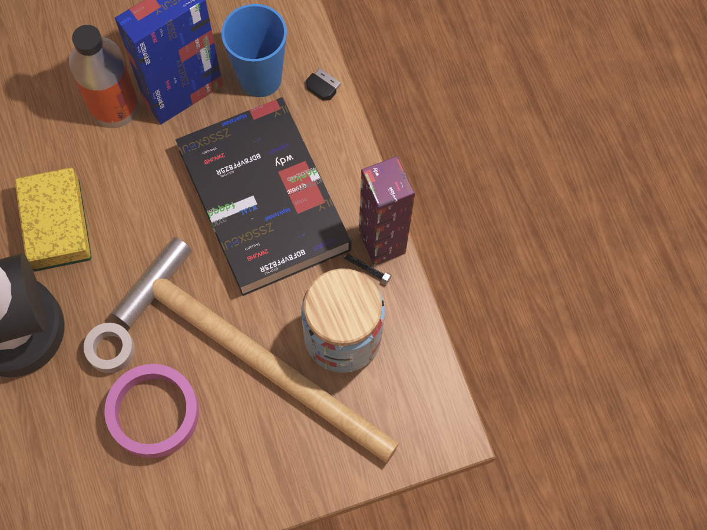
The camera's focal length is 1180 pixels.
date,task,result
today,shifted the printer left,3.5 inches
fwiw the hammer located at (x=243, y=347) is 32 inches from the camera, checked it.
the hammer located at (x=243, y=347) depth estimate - 32 inches
